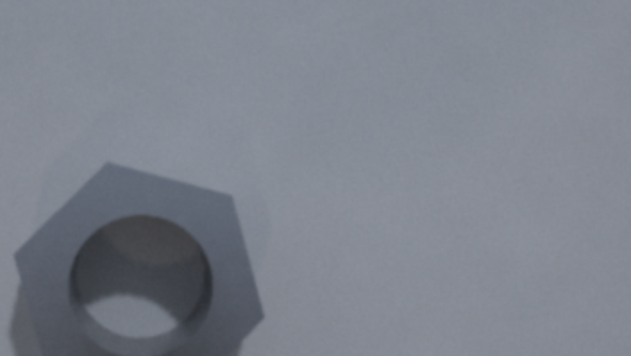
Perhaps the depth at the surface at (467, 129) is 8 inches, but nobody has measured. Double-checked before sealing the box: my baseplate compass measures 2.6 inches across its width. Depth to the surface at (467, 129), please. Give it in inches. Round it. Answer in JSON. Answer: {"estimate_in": 7}
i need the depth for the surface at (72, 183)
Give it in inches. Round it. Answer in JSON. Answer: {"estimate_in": 7}
